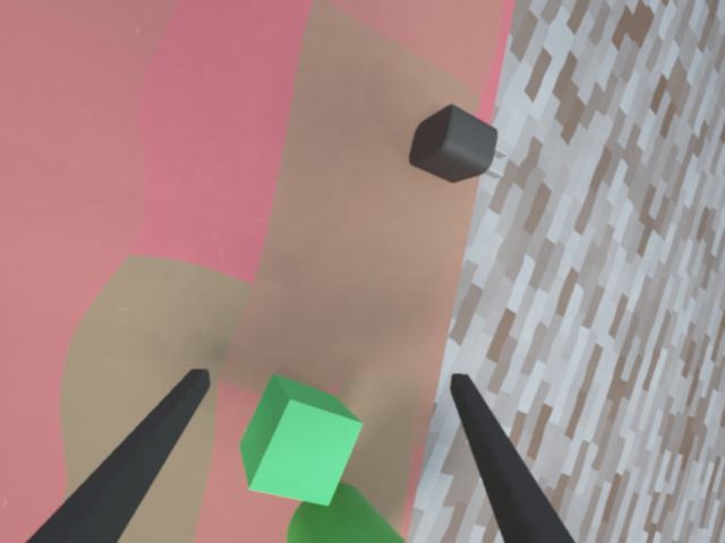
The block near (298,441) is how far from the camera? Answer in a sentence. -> In camera coordinates, the block near (298,441) has a depth of 147 millimeters.
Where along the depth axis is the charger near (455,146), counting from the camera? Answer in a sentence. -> The z-distance from the camera to the charger near (455,146) is 178 millimeters.
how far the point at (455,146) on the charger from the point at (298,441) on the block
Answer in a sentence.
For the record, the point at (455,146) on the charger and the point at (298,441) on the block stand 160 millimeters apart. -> As the crow flies, the point at (455,146) on the charger to the point at (298,441) on the block is 160 millimeters.
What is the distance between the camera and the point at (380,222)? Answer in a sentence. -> The camera depth at the point at (380,222) is 206 millimeters.
